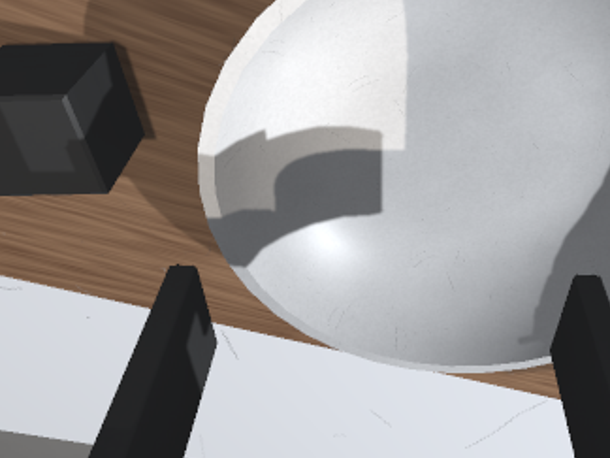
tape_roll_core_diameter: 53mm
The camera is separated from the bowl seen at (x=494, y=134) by 121mm.
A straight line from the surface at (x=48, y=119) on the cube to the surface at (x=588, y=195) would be 115mm long.
